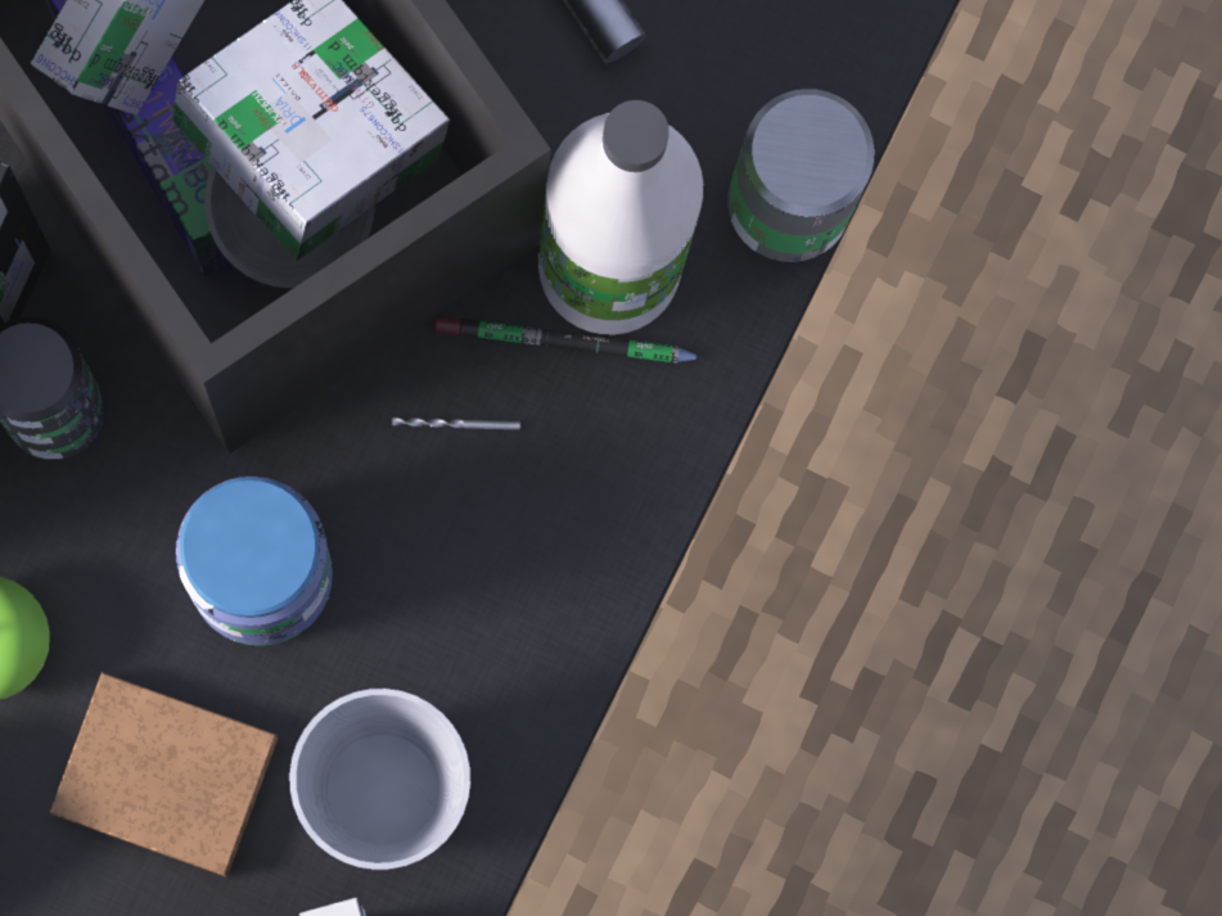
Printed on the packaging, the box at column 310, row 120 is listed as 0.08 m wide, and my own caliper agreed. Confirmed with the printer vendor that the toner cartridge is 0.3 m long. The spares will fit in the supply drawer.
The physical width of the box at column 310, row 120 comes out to 0.08 m.
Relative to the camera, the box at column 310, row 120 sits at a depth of 1.49 m.
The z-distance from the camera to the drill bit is 1.6 m.
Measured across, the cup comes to 0.07 m.
